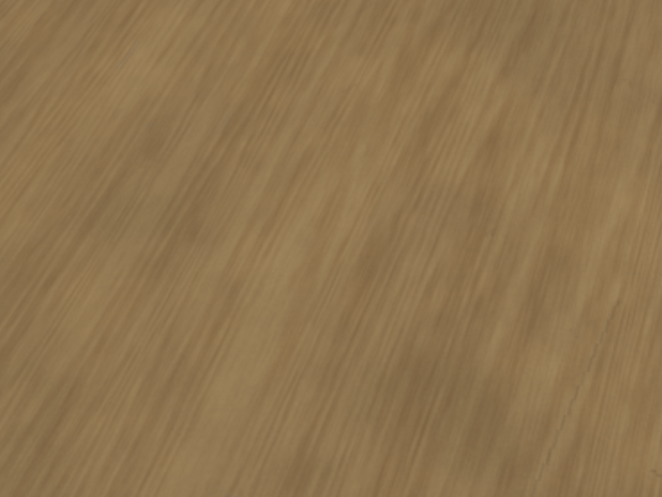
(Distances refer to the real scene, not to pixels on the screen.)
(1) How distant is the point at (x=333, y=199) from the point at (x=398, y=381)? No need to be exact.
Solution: 7 cm
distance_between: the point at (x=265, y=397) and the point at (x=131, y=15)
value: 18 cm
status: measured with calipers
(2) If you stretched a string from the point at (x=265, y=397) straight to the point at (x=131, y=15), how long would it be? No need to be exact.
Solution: 18 cm
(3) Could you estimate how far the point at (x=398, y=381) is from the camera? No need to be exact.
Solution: 19 cm
